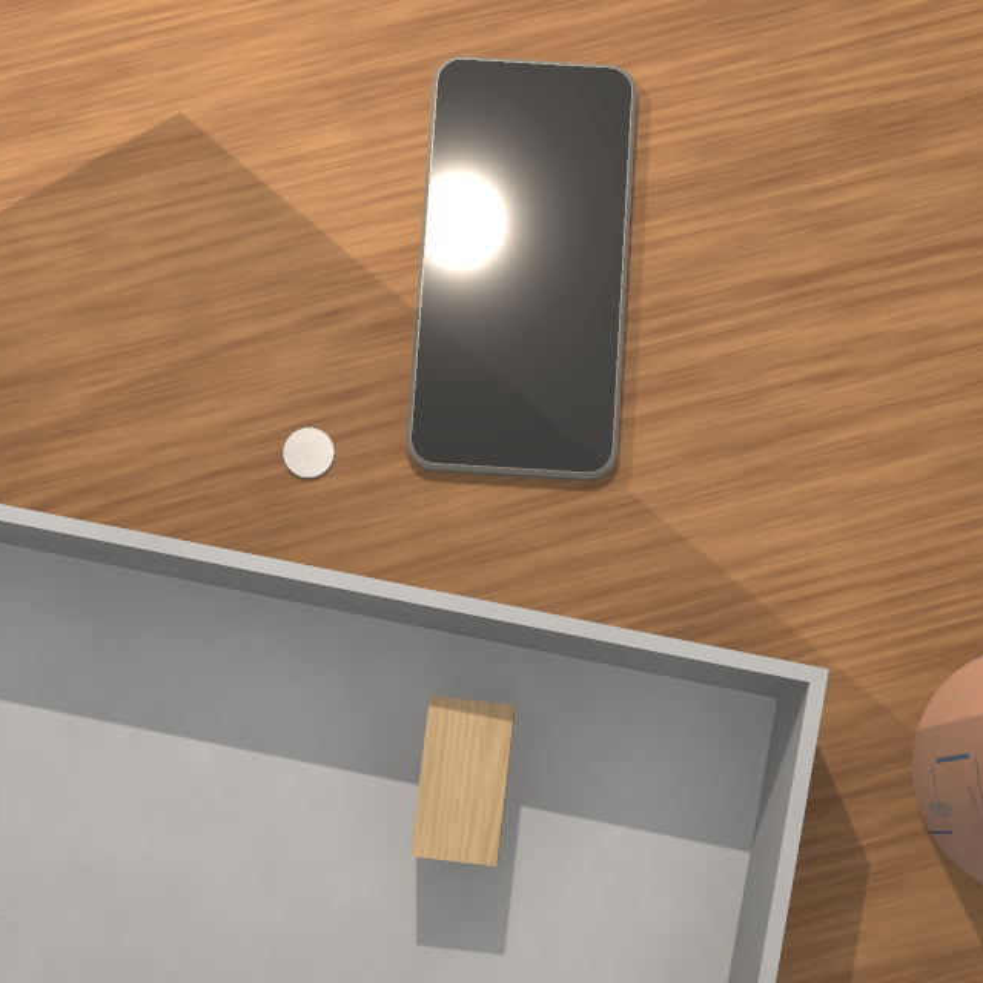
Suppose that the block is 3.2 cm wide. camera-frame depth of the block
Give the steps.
Actual span ≈ 3.2 cm (your figure)
Edges: (421, 776), (505, 785)
Apparent span = sqrt((505 - 421)^2 + (785 - 776)^2) = 84 px
Focal length ≈ 1840 px
Depth = focal length * actual span / apparent span = 1840 * 3.2 / 84 = 70.1 cm
